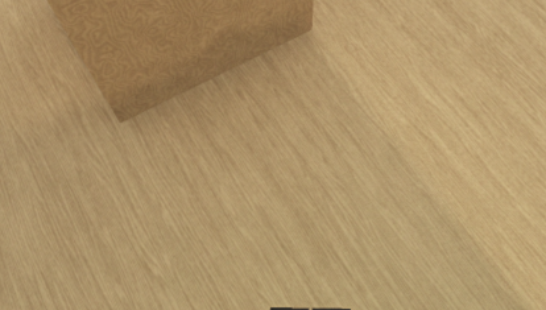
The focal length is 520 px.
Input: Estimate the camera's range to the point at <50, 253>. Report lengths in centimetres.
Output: 124.8 centimeters.
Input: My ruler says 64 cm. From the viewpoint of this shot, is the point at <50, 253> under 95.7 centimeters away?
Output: Yes.
